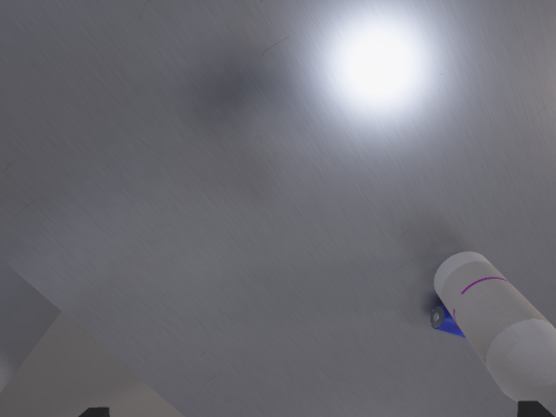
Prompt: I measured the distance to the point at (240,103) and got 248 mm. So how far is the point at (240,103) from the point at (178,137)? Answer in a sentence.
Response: It comes to 43 mm.

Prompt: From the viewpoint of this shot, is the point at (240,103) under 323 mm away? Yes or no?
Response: Yes.

